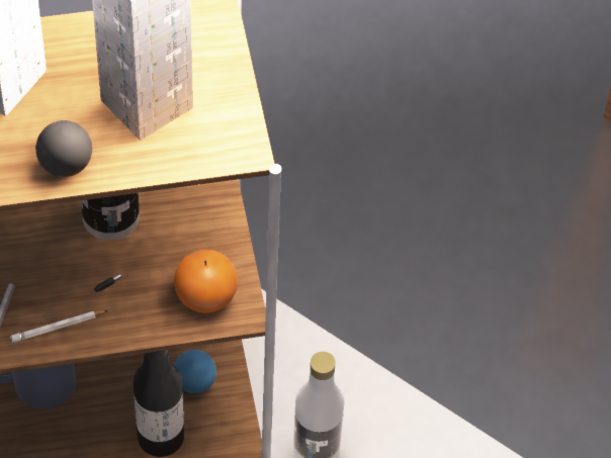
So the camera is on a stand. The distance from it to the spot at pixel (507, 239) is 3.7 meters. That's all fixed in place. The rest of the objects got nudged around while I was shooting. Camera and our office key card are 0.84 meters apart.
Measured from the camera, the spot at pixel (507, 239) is 3.7 meters away.
